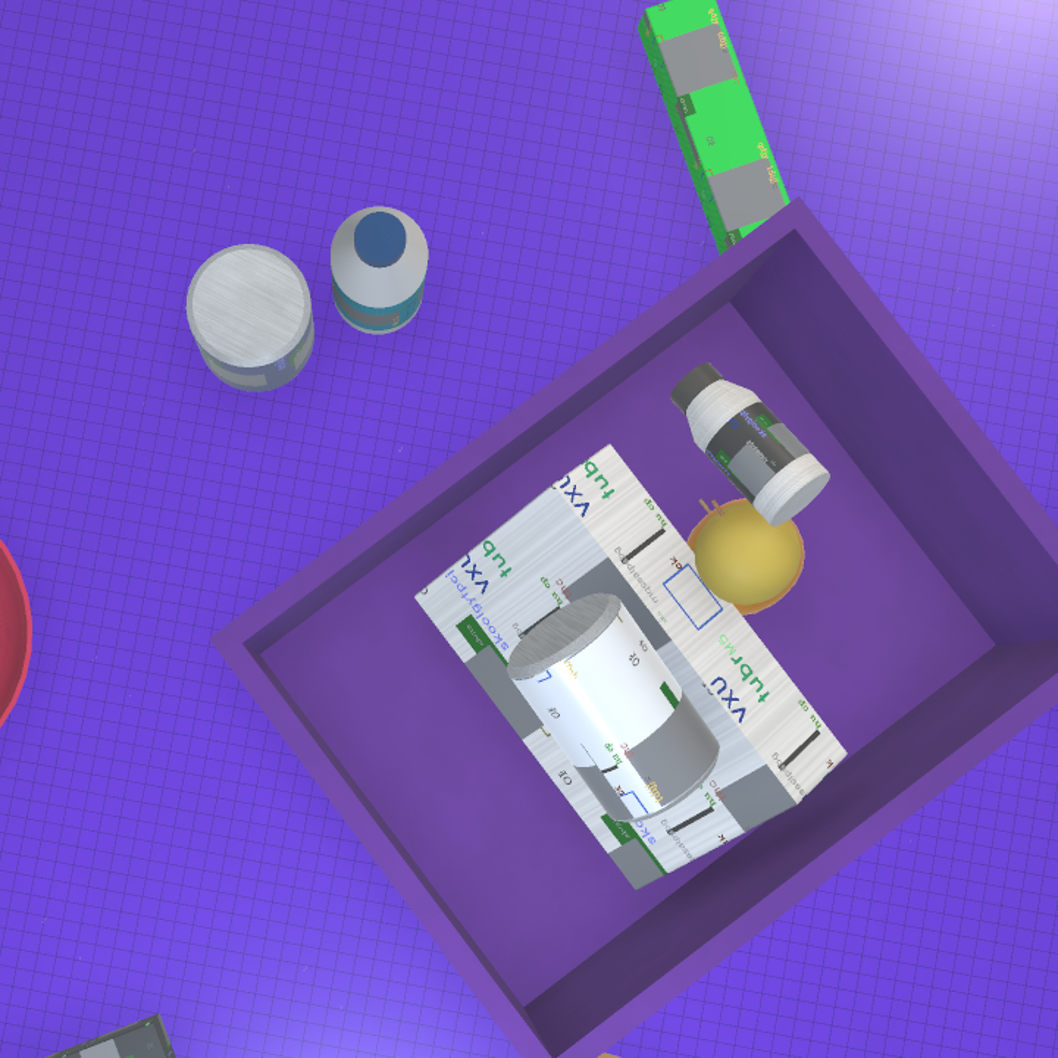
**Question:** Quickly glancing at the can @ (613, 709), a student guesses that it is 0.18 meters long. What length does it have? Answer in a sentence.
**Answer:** I'd say 0.12 meters.

